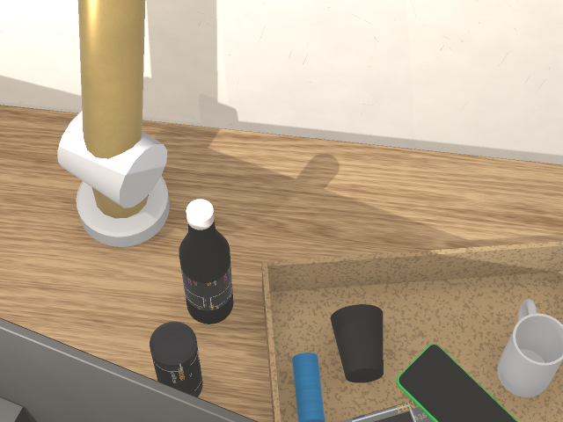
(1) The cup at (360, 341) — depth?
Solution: 127.6 cm.
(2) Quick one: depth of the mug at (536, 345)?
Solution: 131.7 cm.
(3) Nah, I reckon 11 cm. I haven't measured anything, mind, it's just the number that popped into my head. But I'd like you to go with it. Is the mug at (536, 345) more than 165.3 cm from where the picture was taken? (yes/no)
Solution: No.
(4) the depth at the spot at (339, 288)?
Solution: 137.9 cm.
